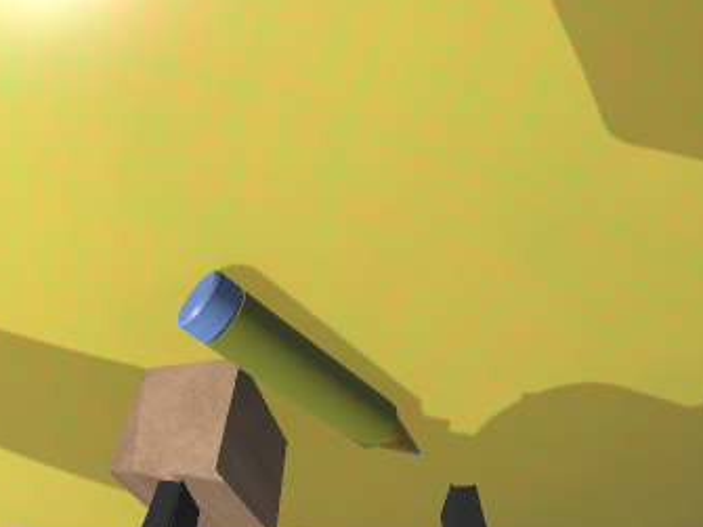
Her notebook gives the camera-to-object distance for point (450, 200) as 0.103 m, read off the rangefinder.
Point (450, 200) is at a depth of 0.103 m.
